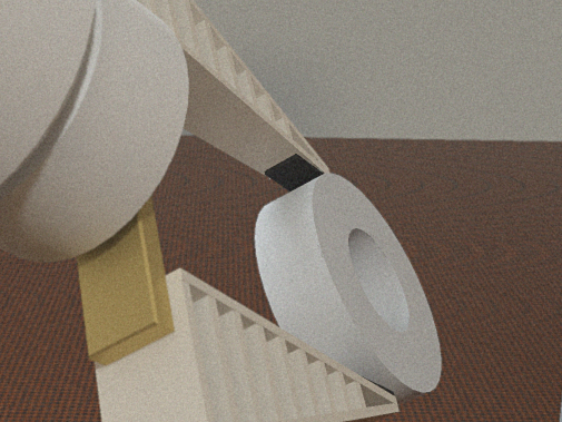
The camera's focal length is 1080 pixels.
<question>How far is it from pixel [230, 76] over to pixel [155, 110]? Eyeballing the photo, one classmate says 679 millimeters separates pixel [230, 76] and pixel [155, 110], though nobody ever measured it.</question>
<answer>roughly 90 millimeters</answer>
